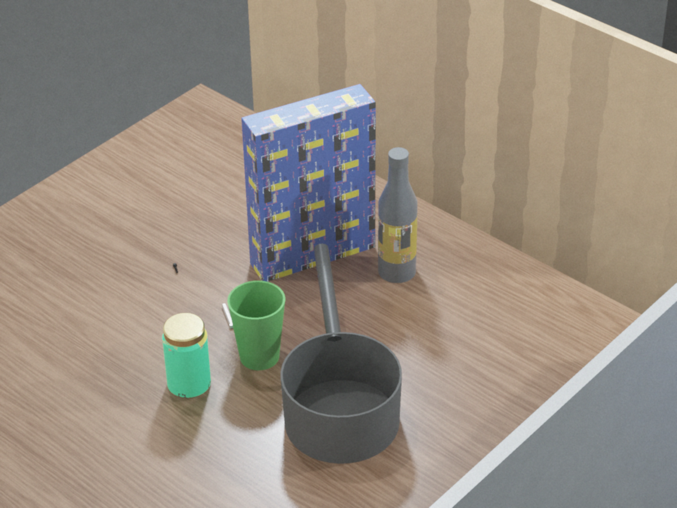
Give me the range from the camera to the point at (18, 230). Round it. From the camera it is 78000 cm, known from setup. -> 78000 cm can't be right. It looks like about 280 cm.
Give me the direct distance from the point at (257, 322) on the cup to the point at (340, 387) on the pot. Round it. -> 16 cm
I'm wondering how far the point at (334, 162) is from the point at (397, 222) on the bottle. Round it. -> 13 cm
